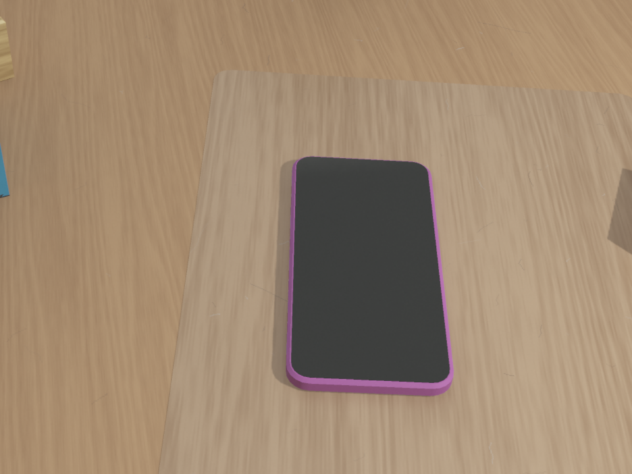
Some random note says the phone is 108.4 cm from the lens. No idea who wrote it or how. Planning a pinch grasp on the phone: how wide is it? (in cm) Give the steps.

Distance from the camera ≈ 50.8 cm
Edges: (289, 273), (442, 278)
Apparent size = √((442 - 289)² + (278 - 273)²) = 153 px
Focal length ≈ 1060 px
Actual size = distance from the camera · apparent size / focal length = 50.8 · 153 / 1060 = 7.3 cm
